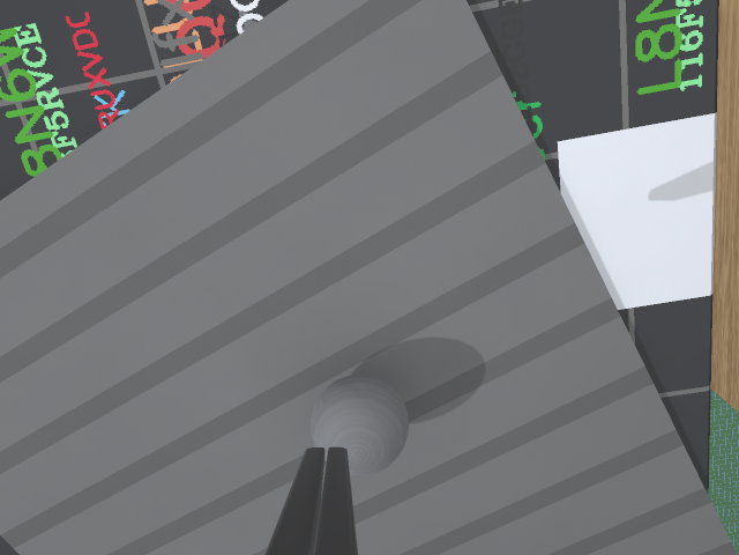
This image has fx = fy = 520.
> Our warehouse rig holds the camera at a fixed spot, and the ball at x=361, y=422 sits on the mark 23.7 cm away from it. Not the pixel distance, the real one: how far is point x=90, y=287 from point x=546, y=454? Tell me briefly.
Straight line: 26 cm.
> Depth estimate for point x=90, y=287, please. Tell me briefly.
The depth is 26.6 cm.
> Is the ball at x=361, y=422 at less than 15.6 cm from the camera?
No.
